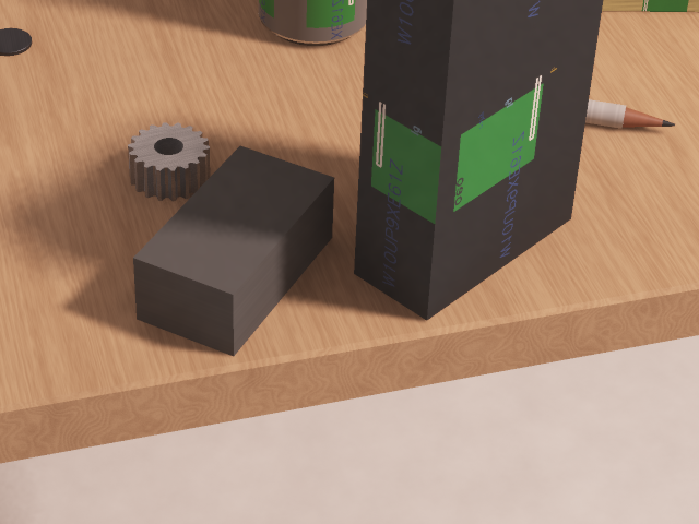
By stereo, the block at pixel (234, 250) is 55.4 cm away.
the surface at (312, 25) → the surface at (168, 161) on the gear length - 10.1 cm
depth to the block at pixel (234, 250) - 55.4 cm
